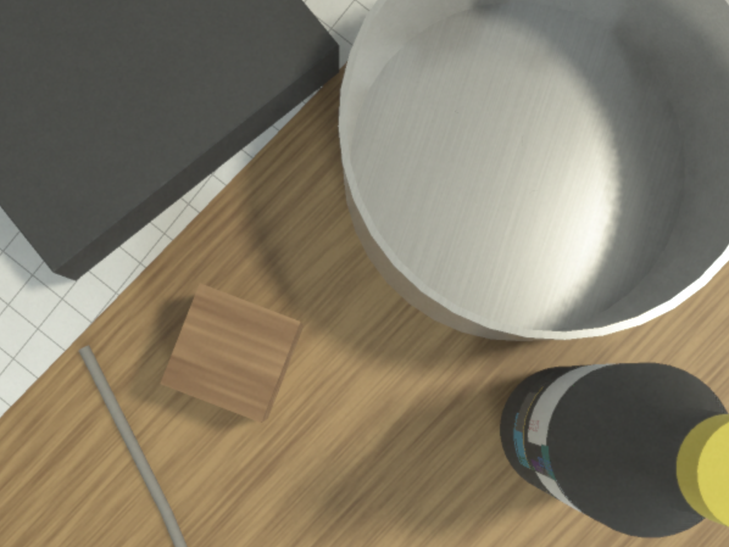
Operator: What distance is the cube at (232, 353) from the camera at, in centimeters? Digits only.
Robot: 45.6
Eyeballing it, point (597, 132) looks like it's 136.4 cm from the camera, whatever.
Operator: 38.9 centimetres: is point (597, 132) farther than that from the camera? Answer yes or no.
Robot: Yes
